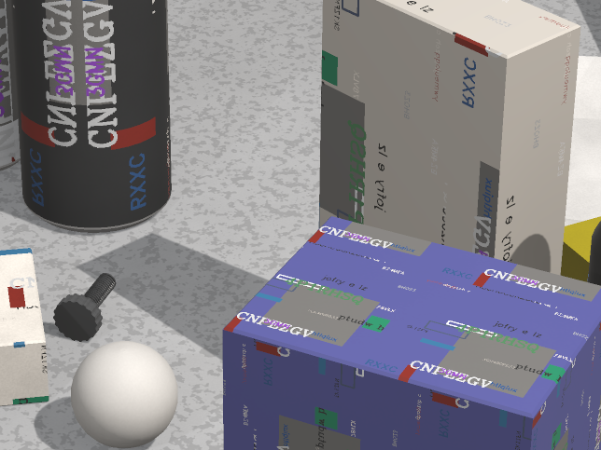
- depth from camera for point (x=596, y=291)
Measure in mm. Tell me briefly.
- Point (x=596, y=291) is at a depth of 611 millimetres.
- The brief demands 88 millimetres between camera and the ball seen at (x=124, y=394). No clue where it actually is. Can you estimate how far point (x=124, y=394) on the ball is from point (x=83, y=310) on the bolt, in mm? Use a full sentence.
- Measured in 3D, the distance from point (x=83, y=310) on the bolt to point (x=124, y=394) on the ball is 84 millimetres.
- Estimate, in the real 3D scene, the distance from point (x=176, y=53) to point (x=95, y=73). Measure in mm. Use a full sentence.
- In the real scene, point (x=176, y=53) and point (x=95, y=73) are separated by 198 millimetres, point to point.
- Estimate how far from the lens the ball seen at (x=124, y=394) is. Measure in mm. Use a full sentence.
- The distance from the camera to the ball seen at (x=124, y=394) is 798 millimetres.
